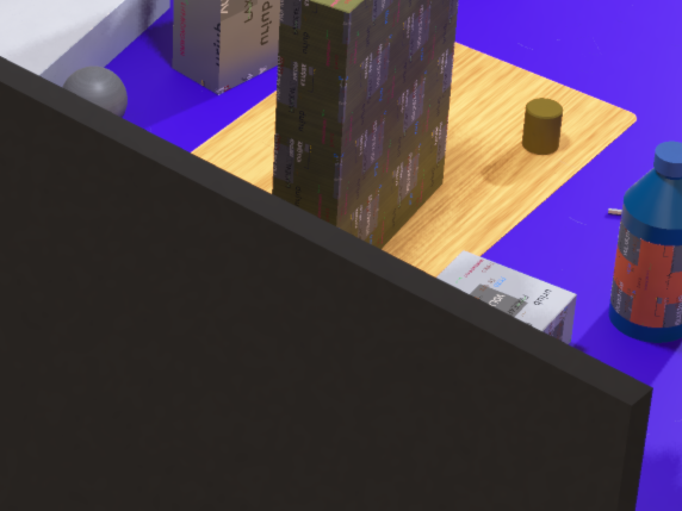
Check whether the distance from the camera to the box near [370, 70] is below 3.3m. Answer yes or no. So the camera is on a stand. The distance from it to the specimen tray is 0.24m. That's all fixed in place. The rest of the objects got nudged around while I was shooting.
yes
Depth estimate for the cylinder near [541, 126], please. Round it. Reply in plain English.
The cylinder near [541, 126] sits 2.4m from the camera.
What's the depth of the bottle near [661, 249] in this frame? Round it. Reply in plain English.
Measured from the camera, the bottle near [661, 249] is 2.2m away.
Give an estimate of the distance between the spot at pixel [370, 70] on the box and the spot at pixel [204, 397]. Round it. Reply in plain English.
The direct distance between the spot at pixel [370, 70] on the box and the spot at pixel [204, 397] works out to 0.5m.
